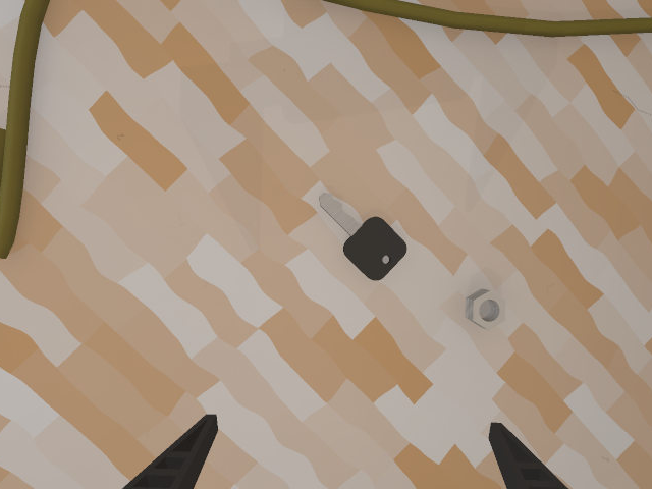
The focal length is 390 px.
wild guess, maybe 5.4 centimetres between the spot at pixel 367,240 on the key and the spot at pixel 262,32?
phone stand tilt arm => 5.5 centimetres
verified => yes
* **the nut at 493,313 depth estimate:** 18 centimetres
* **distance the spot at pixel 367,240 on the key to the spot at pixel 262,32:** 10.3 centimetres
